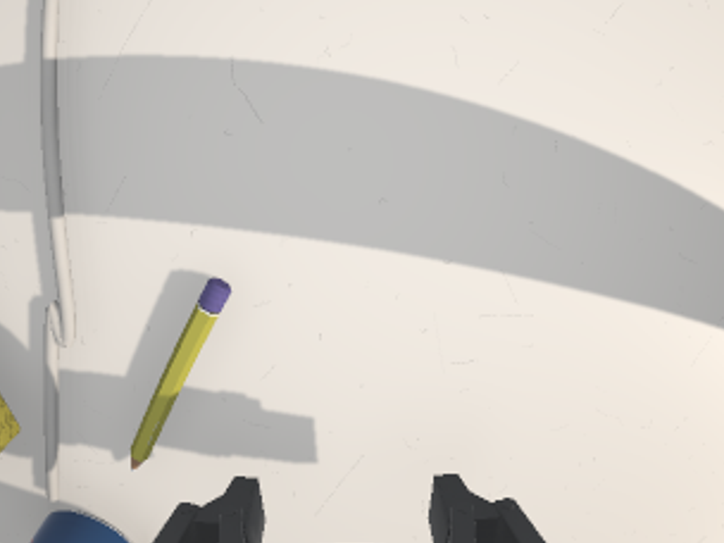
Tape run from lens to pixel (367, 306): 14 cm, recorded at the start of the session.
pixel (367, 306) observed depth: 14 cm.
